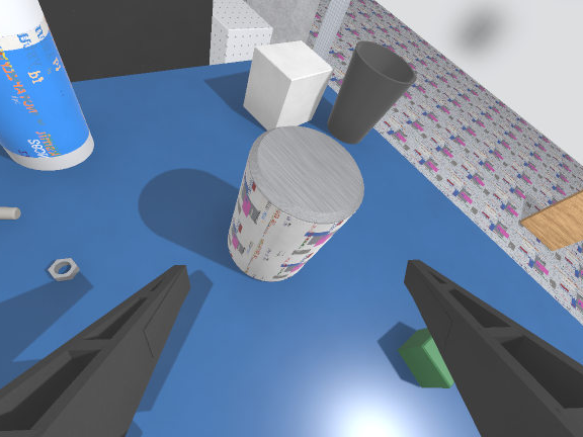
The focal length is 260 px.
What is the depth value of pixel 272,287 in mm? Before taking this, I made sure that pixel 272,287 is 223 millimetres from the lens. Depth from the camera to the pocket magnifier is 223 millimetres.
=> 223
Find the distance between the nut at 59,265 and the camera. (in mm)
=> 182
